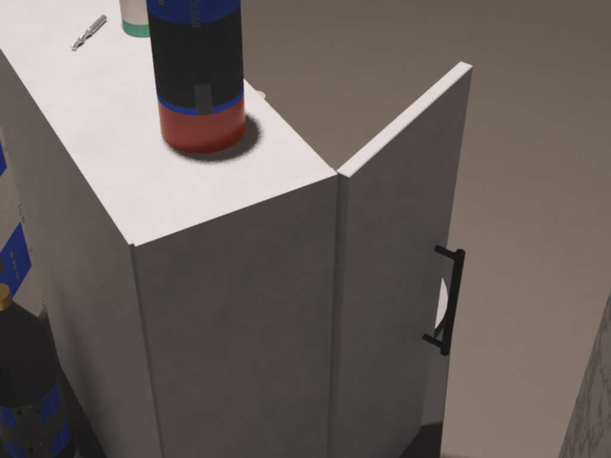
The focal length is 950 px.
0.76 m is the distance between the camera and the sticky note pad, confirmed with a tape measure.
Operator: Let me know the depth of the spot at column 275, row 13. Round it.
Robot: approx. 3.97 m
